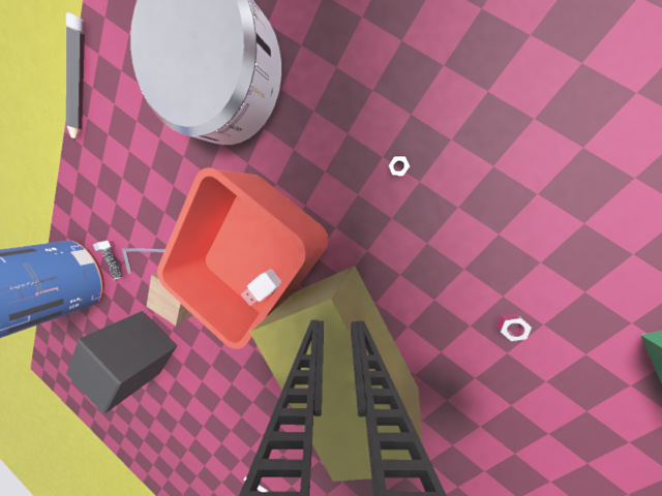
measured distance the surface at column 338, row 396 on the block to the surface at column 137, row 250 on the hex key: 22.2 centimeters
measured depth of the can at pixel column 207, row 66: 12.3 centimeters
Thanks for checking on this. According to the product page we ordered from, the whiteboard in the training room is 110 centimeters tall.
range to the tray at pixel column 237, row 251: 18.2 centimeters
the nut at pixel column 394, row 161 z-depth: 13.3 centimeters
